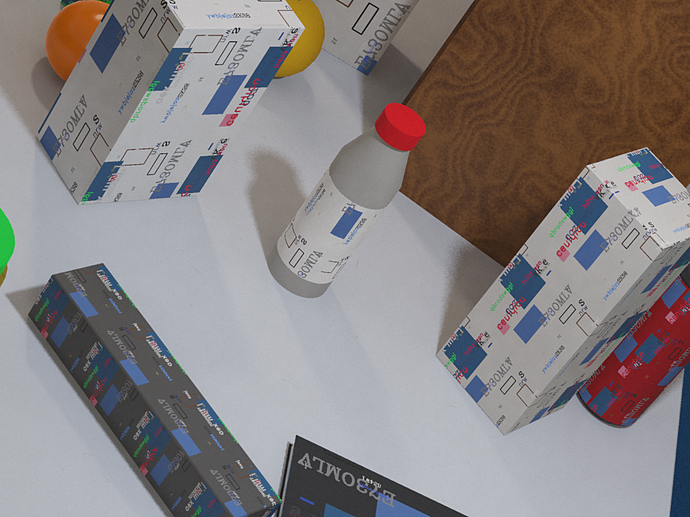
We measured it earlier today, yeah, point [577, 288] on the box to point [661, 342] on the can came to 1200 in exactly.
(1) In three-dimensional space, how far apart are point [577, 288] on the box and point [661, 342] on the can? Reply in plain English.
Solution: That 1200 in doesn't fit this picture. I'd estimate 4.3 in.
